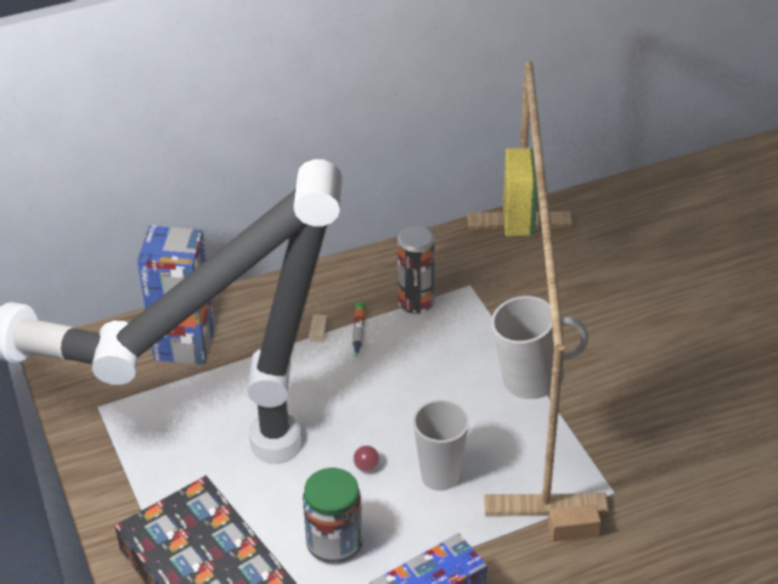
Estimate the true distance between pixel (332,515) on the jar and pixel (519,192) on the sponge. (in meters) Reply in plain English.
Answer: It's about 0.51 m.
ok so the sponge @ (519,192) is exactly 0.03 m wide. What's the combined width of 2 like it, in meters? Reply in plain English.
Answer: It works out to 0.06 m.
